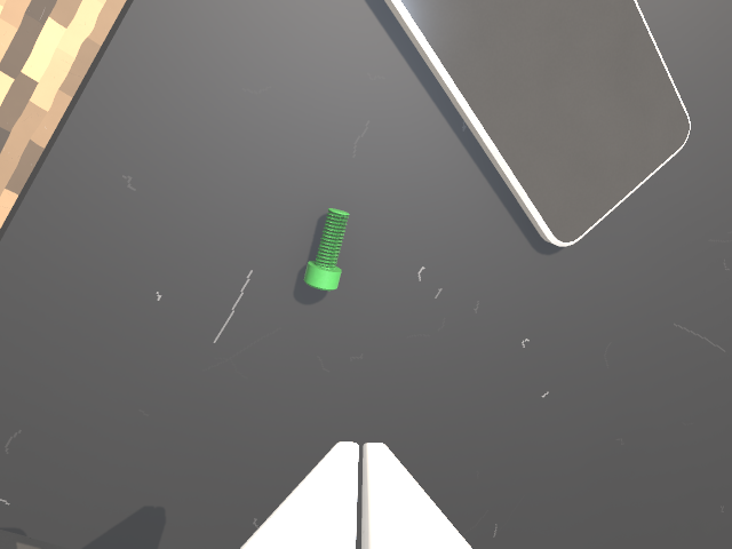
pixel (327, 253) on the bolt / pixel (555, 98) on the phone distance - 10 centimeters.
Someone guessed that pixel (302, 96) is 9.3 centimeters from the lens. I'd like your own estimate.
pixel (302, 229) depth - 19 centimeters.
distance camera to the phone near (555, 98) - 19.3 centimeters.
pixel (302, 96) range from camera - 17.7 centimeters.
